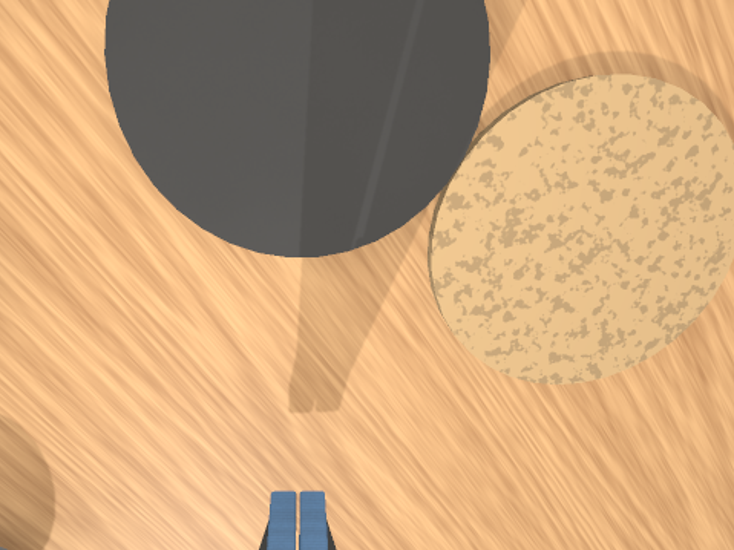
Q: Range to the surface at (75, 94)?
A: approx. 4.5 inches
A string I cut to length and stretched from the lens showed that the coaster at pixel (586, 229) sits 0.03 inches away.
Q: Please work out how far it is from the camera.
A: Roughly 5.6 inches. The 0.03 inches figure must have the wrong number or unit.
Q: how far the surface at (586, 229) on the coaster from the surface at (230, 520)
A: approx. 5.7 inches
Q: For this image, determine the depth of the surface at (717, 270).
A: approx. 6 inches
